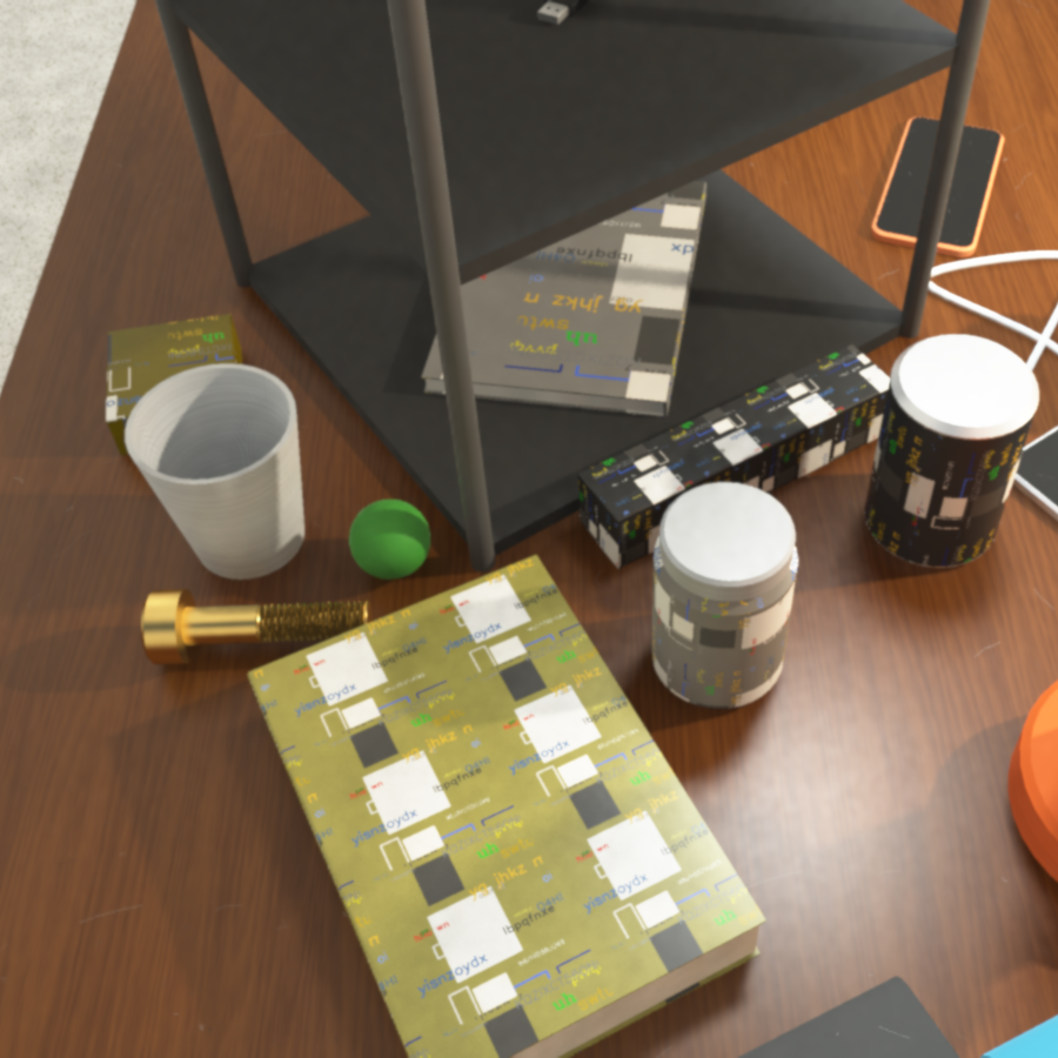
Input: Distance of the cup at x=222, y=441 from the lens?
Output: about 74.2 centimeters
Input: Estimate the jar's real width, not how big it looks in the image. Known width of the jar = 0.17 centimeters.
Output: 0.17 centimeters can't be right. It looks like about 6.4 centimeters.
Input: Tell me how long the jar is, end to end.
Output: about 11.4 centimeters
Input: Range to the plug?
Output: about 72 centimeters
